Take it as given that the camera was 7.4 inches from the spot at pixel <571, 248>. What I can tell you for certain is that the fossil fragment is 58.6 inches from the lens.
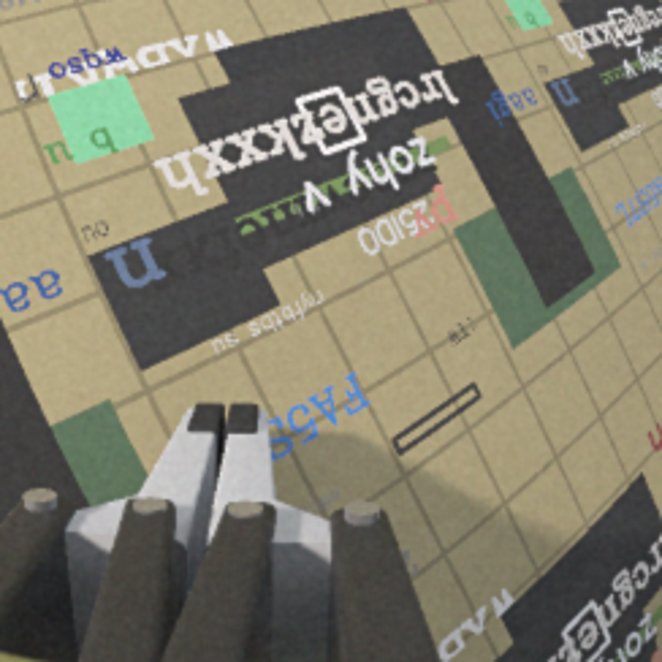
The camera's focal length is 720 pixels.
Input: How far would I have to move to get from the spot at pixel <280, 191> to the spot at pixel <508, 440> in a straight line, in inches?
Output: 3.1 inches.
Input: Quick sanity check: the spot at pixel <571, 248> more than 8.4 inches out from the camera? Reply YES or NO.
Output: NO.
